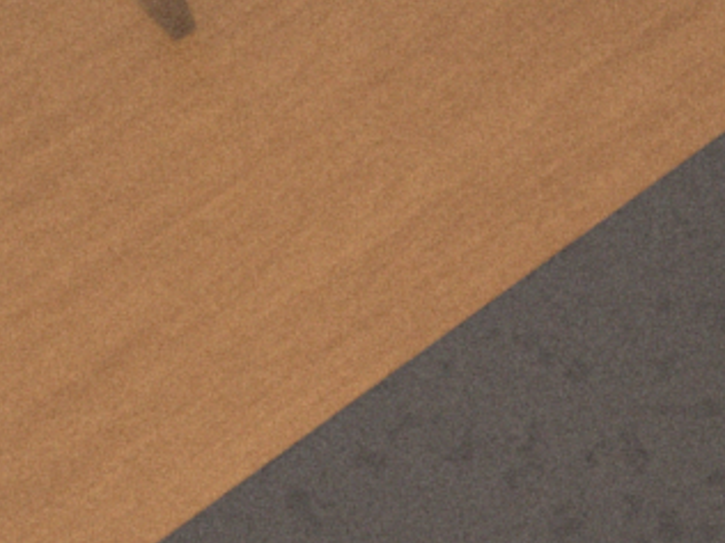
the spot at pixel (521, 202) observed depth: 137.8 centimeters
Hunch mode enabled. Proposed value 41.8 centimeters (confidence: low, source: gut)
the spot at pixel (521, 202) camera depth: 137.8 centimeters
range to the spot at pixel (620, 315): 20.2 centimeters
